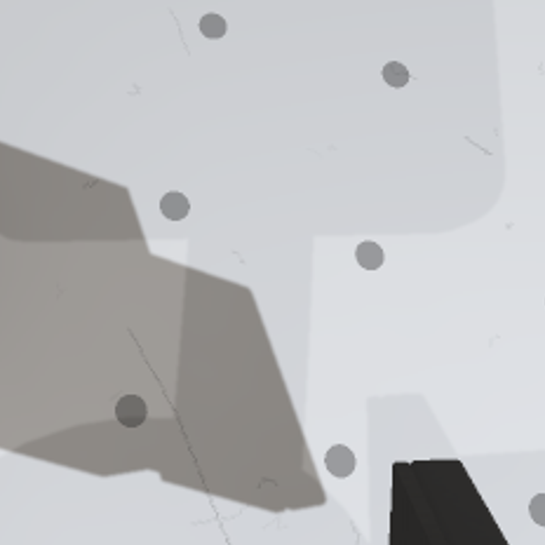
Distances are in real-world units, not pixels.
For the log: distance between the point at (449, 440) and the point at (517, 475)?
1 centimeter
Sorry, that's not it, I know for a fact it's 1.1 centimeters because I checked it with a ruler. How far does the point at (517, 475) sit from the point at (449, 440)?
1.1 centimeters
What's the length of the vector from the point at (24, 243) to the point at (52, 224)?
0.5 centimeters
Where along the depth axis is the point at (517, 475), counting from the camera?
16.5 centimeters
